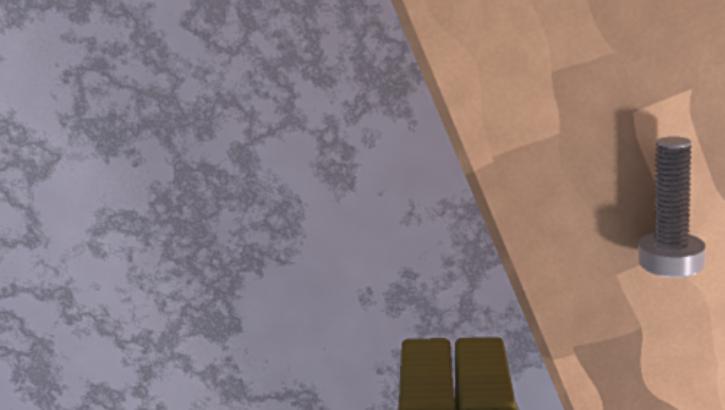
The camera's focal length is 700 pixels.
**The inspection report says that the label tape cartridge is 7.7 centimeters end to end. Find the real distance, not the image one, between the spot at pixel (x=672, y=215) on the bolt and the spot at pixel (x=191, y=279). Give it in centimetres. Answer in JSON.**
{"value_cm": 78.1}

